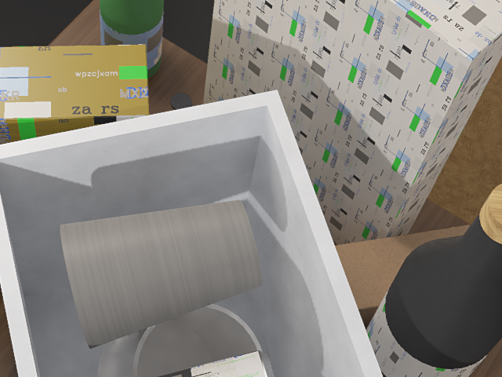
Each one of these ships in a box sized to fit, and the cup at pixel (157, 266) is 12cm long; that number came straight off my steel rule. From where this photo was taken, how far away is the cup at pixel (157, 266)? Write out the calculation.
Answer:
True size = 12.0 cm, as given
Opposite edges: (71, 287), (254, 241)
Size in the image = √((254 - 71)² + (287 - 241)²) = 189 px
Focal length ≈ 1040 px
Distance = focal length · true size / size in the image = 1040 · 12.0 / 189 = 66.0 cm
